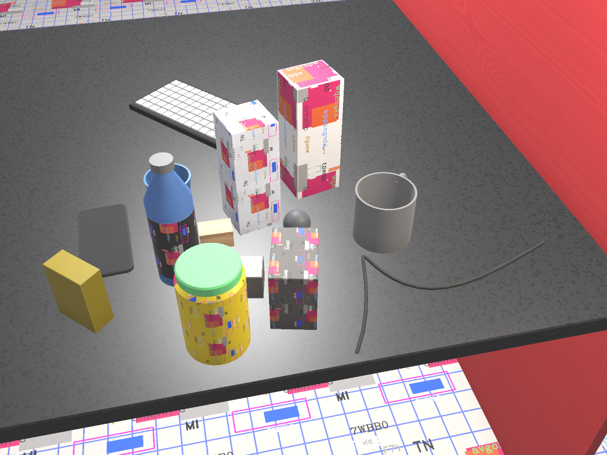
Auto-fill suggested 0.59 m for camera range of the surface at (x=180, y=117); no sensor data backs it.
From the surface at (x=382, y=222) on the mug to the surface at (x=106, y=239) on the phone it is 0.415 m.
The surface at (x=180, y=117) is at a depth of 1.209 m.
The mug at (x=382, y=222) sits 0.912 m from the camera.
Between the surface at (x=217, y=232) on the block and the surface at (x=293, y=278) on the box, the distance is 0.208 m.
